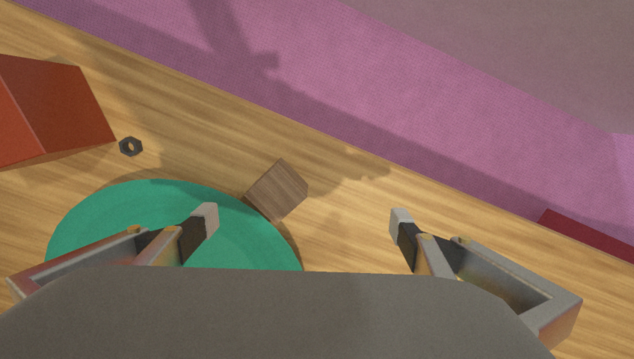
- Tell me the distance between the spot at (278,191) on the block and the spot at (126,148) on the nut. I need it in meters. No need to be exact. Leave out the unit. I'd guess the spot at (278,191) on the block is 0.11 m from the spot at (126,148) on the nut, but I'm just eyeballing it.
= 0.12
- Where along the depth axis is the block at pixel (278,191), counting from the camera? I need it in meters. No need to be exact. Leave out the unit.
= 0.18
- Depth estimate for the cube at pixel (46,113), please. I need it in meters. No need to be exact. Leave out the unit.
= 0.15
